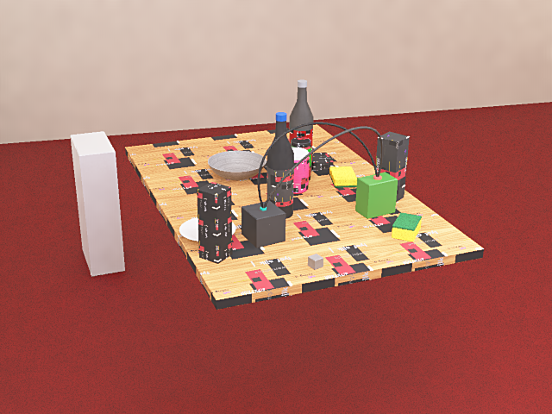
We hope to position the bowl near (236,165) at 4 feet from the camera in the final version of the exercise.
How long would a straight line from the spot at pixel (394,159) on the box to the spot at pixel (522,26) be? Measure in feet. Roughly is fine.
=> Approximately 13 feet
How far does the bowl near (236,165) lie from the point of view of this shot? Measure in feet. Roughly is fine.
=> Approximately 8 feet
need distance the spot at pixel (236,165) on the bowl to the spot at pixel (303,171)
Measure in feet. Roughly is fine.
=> Approximately 1 foot
